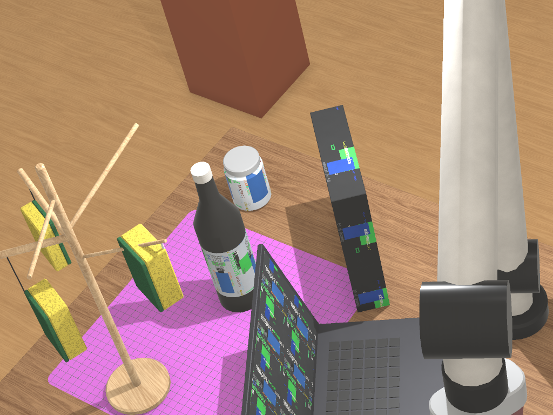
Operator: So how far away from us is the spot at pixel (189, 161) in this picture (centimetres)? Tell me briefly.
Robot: Roughly 381 cm from the viewpoint.
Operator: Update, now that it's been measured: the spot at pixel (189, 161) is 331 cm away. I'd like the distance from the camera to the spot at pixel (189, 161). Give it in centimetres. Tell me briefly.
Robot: It's 331 cm away.
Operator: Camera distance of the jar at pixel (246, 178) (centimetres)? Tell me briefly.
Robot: It's 209 cm away.
